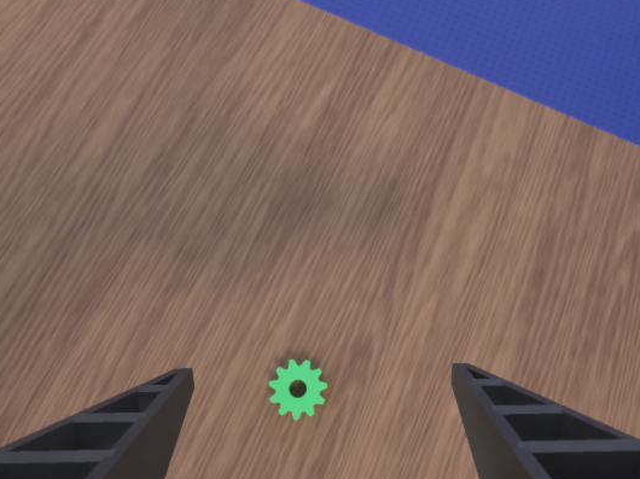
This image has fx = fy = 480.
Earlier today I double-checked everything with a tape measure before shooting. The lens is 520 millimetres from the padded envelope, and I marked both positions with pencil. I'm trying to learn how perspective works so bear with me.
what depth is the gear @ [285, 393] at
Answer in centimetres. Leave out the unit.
22.4

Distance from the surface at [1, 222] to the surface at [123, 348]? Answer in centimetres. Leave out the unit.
9.1

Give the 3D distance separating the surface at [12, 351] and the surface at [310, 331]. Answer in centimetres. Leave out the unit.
14.1

